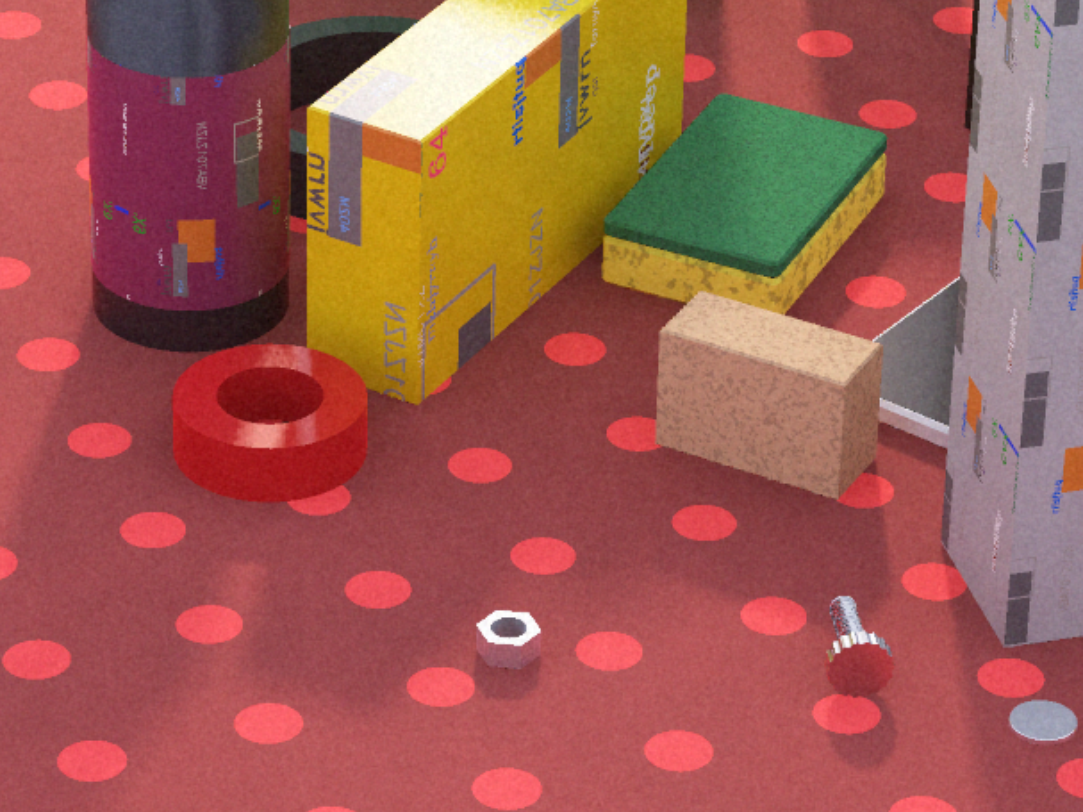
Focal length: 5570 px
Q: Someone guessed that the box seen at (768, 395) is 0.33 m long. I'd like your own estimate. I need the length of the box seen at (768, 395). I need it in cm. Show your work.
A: Depth ≈ 165.9 cm
Endpoints: (659, 361), (876, 427)
Apparent size = sqrt((876 - 659)^2 + (427 - 361)^2) = 227 px
Real size = depth * apparent size / focal length = 165.9 * 227 / 5570 = 6.8 cm
